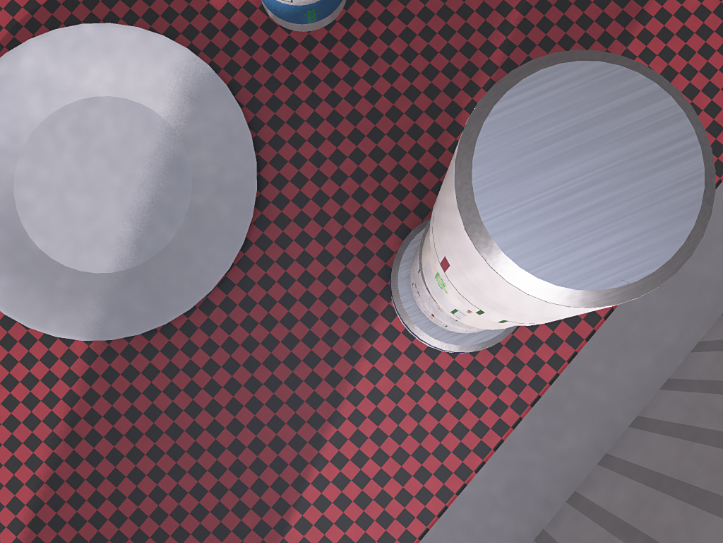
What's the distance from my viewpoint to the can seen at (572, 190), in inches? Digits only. 10.4
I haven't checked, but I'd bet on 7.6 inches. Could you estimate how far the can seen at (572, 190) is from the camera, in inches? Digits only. 10.4
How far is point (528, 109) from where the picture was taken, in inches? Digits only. 10.4
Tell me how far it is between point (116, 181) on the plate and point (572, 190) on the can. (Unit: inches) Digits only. 17.9
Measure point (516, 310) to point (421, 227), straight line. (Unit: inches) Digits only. 12.8
